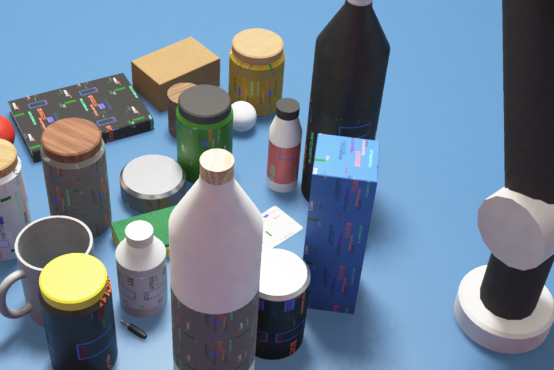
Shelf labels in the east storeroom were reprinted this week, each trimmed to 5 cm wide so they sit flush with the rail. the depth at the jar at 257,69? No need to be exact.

127 cm.

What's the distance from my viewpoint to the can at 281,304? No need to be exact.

95 cm.

